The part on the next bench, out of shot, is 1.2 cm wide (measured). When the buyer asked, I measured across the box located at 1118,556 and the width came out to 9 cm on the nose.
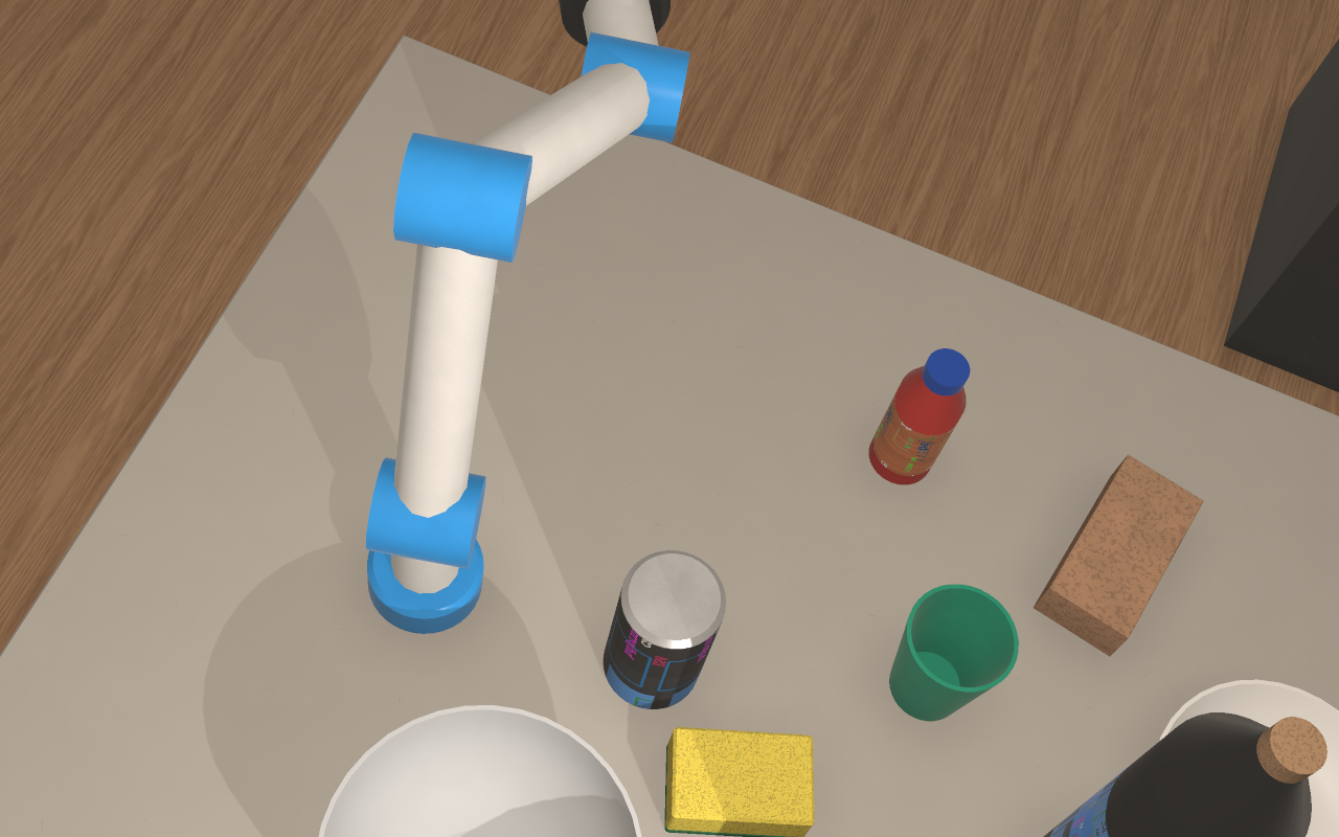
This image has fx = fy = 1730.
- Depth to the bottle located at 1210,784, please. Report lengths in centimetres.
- 125.6 cm
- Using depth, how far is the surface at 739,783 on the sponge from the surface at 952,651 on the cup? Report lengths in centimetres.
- 26.1 cm
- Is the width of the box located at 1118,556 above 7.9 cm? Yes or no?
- yes
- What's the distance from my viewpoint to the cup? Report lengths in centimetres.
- 165.1 cm
